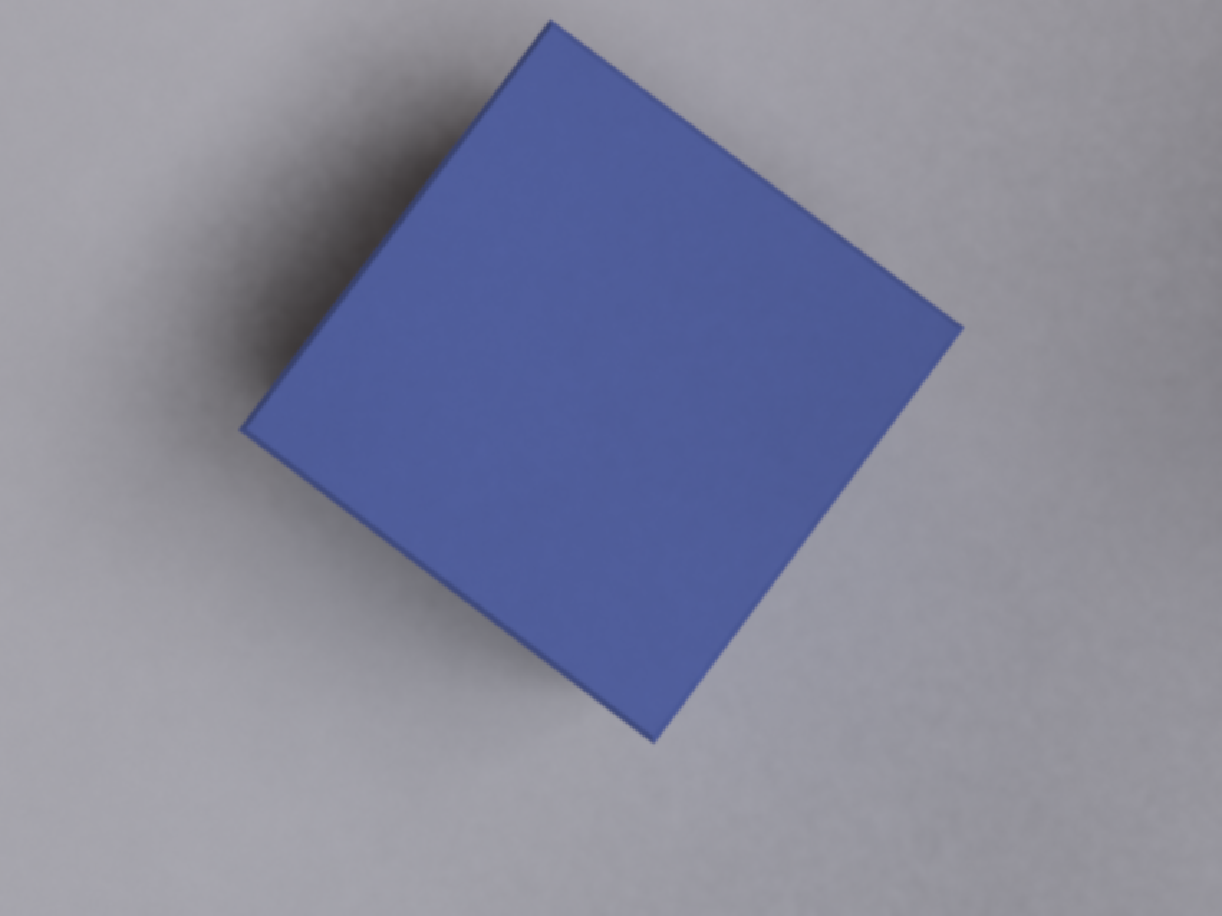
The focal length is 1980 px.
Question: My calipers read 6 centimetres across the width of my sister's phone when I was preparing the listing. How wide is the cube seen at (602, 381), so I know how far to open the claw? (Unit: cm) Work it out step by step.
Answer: Distance from the camera ≈ 21.6 cm
Endpoints: (394, 224), (808, 535)
Size in pixels = sqrt((808 - 394)^2 + (535 - 224)^2) = 518 px
Real size = distance from the camera * size in pixels / focal length = 21.6 * 518 / 1980 = 5.7 cm
